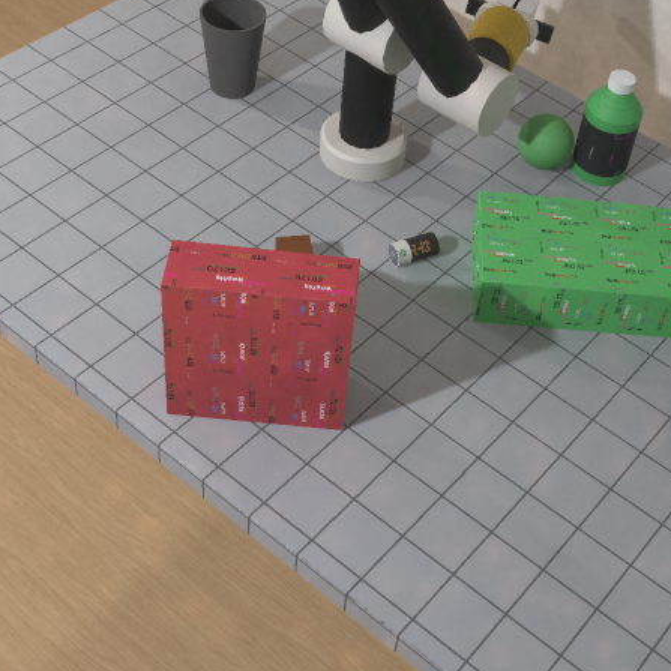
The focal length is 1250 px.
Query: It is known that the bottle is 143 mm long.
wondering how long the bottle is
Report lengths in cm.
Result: 14.3 cm.
